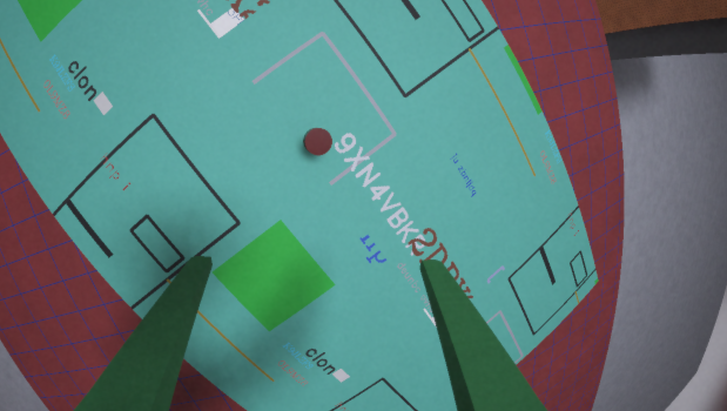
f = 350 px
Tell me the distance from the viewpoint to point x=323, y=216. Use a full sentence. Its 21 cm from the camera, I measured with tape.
The distance between the lens and point x=323, y=216 is 21 cm.
